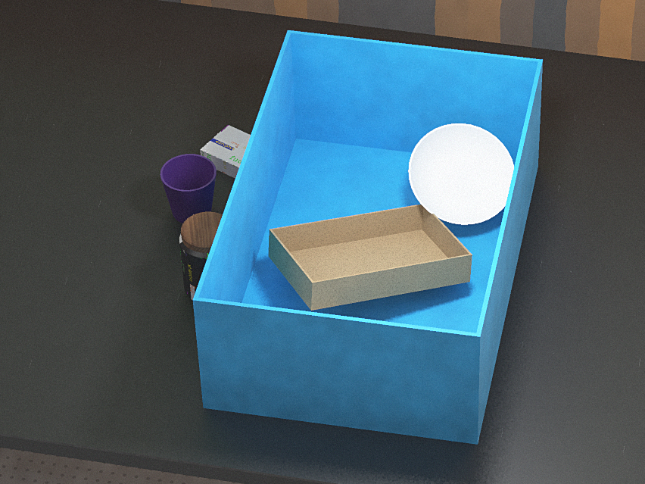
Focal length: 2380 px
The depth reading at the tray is 3.6 m.
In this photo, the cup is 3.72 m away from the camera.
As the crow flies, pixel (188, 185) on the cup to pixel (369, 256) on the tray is 0.33 m.
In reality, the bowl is 0.16 m wide.
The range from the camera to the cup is 3.72 m.
